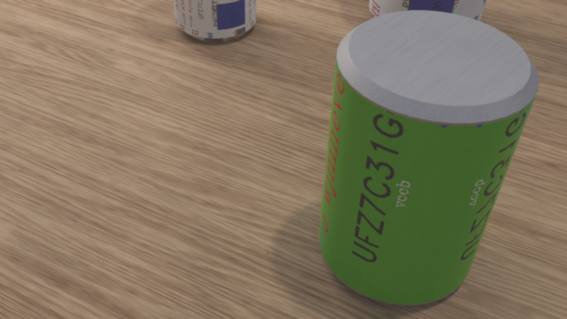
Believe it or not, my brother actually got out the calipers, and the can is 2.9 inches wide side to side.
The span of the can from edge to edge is 2.9 inches.
